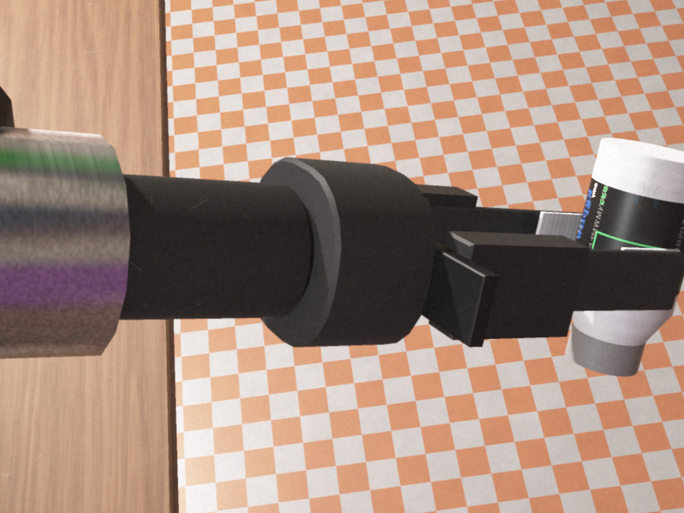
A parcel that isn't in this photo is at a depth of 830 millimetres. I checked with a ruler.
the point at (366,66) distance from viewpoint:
2211 millimetres
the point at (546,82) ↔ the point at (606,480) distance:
904 millimetres
